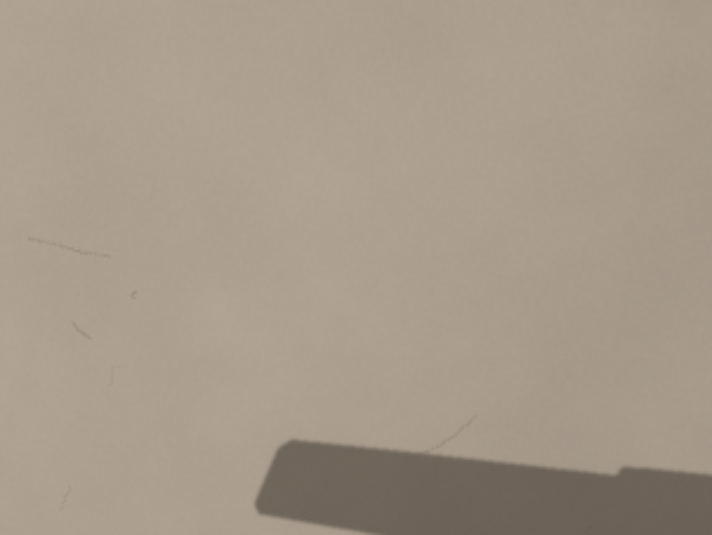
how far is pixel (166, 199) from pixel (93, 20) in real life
1.3 inches
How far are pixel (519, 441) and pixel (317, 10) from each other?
3.4 inches
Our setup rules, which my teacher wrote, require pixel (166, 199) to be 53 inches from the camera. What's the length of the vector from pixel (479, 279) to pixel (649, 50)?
1.7 inches
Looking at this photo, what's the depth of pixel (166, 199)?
4.5 inches
